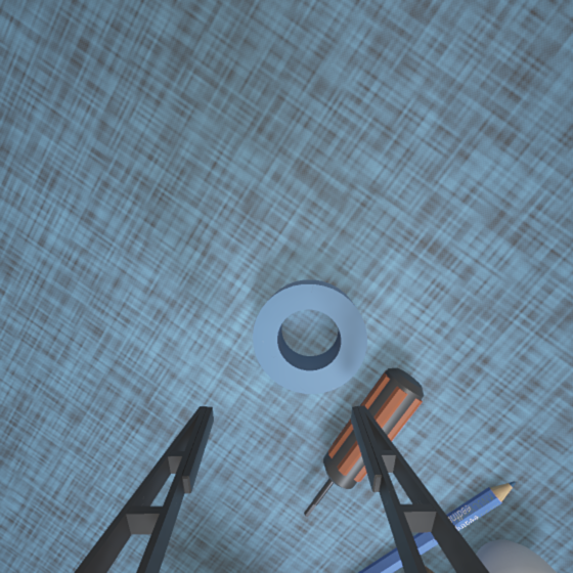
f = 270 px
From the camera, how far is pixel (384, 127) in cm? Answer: About 13.6 cm
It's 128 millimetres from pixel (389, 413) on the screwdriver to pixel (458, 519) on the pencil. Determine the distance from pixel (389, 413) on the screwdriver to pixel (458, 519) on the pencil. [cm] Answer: 12.8 cm
